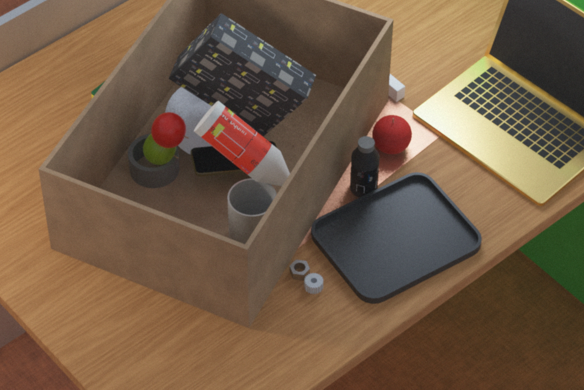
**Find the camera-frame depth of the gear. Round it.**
~3.1 m.

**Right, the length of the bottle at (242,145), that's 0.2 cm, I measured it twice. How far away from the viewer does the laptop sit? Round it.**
~3.4 m.

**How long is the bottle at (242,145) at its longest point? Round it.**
About 0.2 m, going by the photo. Is 0.2 cm a typo?

